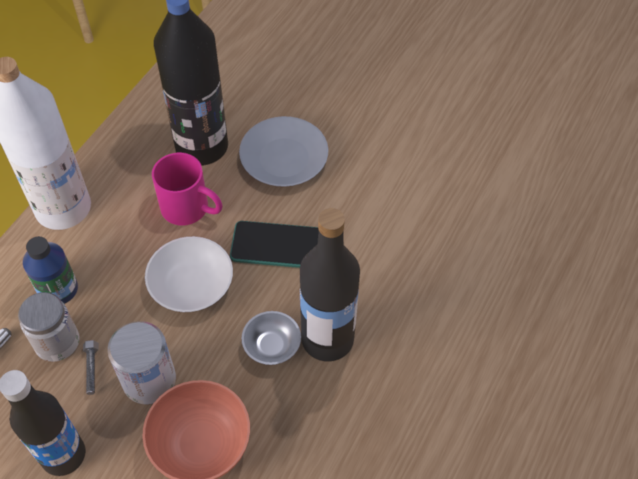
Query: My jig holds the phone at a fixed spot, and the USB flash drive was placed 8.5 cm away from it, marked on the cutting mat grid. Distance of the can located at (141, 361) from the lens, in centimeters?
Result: Approximately 111.4 cm.
